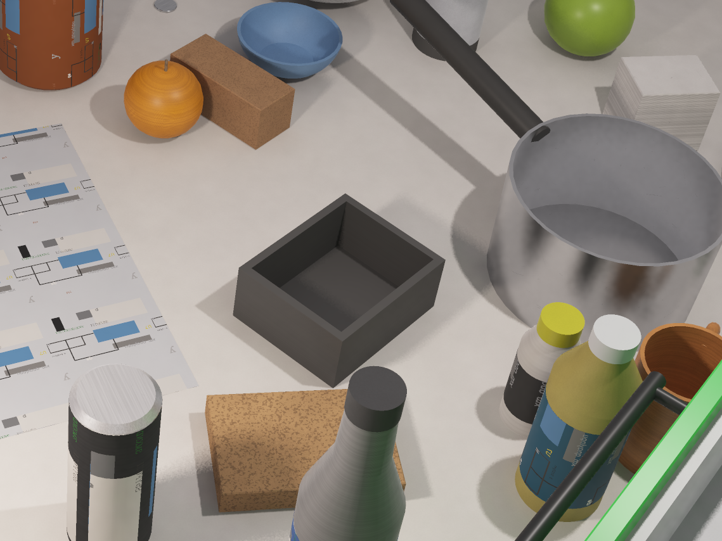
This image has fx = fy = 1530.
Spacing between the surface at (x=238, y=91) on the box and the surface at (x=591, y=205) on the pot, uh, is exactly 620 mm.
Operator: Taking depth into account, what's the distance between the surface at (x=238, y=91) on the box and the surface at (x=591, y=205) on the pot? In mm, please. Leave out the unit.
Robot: 620
